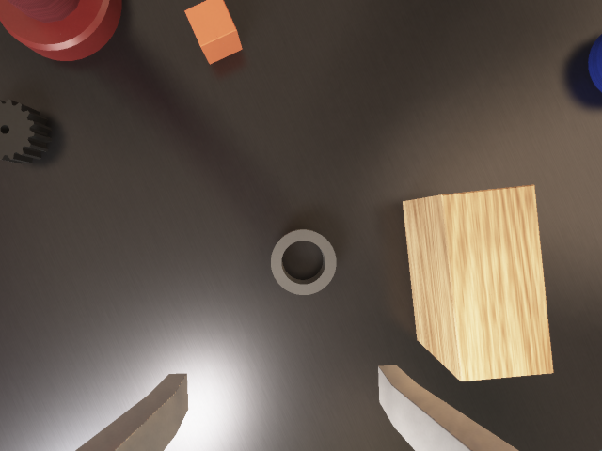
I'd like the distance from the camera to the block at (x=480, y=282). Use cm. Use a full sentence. Relative to the camera, the block at (x=480, y=282) sits at a depth of 20.2 centimeters.
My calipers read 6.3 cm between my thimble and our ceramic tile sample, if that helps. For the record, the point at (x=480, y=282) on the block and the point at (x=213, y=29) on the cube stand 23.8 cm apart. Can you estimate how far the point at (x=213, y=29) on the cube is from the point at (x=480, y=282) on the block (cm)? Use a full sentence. Measured in 3D, the distance from the point at (x=480, y=282) on the block to the point at (x=213, y=29) on the cube is 23.8 centimeters.
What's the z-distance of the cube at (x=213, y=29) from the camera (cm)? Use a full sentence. In camera coordinates, the cube at (x=213, y=29) has a depth of 23.7 centimeters.
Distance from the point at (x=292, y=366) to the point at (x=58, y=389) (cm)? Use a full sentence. The point at (x=58, y=389) and the point at (x=292, y=366) are 18.9 centimeters apart.
